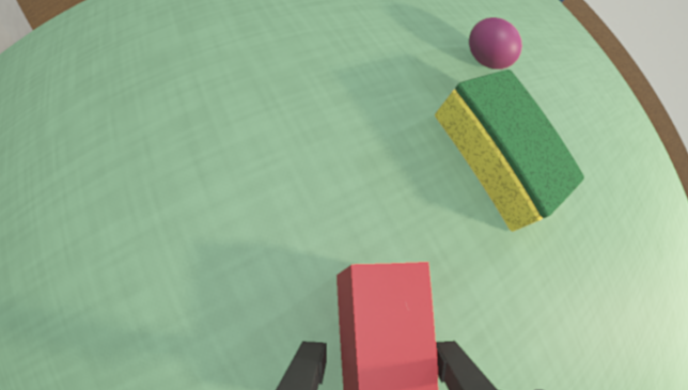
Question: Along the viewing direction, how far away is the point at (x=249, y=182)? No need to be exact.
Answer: The point at (x=249, y=182) sits about 15 cm away.

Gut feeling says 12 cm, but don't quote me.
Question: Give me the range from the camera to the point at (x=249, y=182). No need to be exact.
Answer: The point at (x=249, y=182) sits about 15 cm away.

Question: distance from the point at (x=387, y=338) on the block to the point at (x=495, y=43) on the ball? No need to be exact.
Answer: I get 20 cm.

